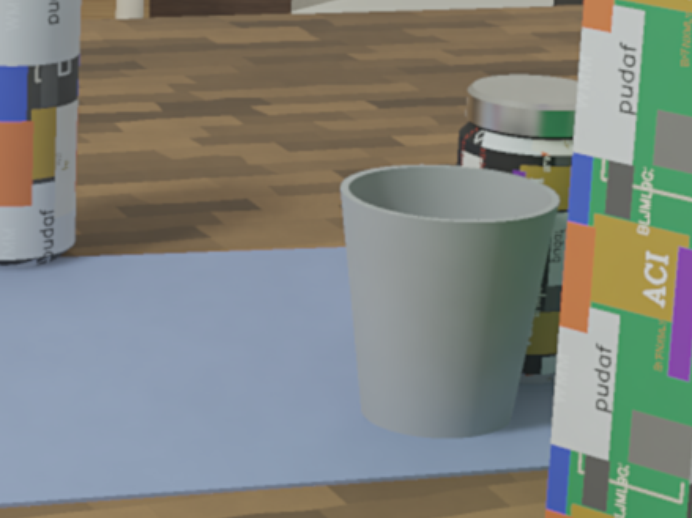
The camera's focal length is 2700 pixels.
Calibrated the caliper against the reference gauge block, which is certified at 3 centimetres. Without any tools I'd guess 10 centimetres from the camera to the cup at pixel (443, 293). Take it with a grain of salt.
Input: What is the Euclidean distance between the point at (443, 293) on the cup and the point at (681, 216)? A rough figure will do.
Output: approx. 18 centimetres
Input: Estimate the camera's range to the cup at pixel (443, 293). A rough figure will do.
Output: approx. 102 centimetres
